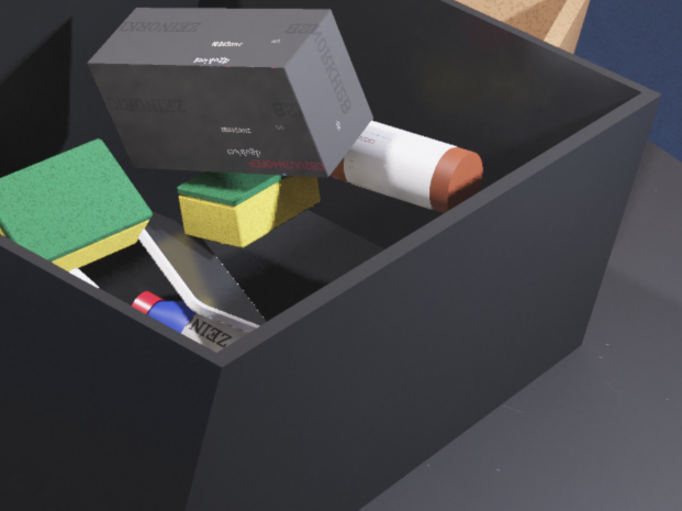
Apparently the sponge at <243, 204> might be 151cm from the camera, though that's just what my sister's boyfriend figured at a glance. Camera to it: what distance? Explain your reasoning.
Actual size ≈ 8.7 cm
Endpoints: (181, 207), (299, 213)
Size in the image = √((299 - 181)² + (213 - 207)²) = 118 px
Focal length ≈ 2870 px
Depth = focal length · actual size / size in the image = 2870 · 8.7 / 118 = 211.6 cm
